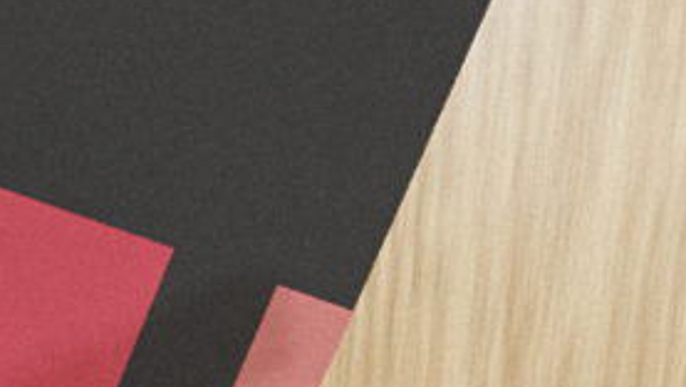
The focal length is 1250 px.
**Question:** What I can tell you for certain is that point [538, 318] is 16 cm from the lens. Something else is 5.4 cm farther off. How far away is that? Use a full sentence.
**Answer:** That comes to 21.4 cm.

